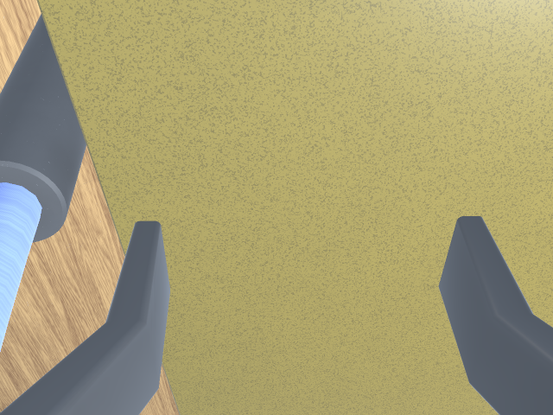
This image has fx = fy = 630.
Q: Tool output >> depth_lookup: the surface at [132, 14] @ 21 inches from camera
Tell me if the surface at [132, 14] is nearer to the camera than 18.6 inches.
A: Nope
